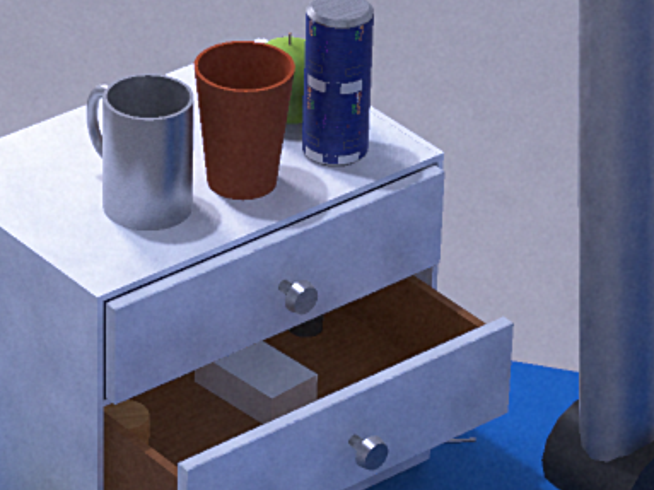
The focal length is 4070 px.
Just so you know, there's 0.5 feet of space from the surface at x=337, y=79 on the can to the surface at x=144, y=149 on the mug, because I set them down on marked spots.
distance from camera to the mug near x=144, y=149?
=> 8.8 feet.
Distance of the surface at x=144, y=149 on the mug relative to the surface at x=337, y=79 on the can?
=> 0.5 feet.
